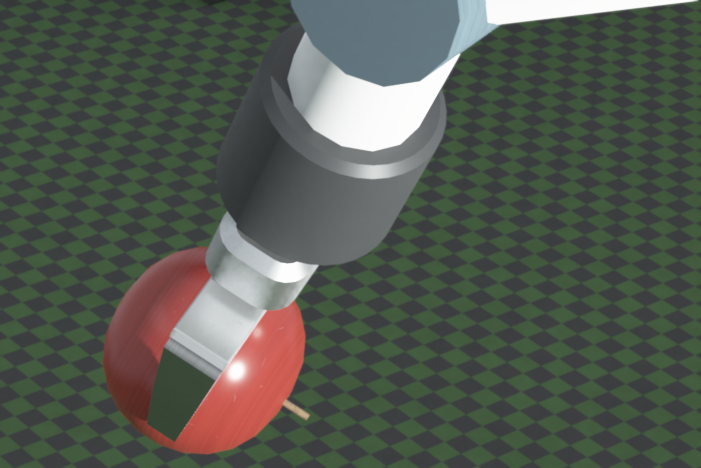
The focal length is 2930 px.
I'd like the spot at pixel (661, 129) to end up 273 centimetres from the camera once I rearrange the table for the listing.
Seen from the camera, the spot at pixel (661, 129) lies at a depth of 359.8 centimetres.
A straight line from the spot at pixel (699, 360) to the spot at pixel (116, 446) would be 64.8 centimetres long.
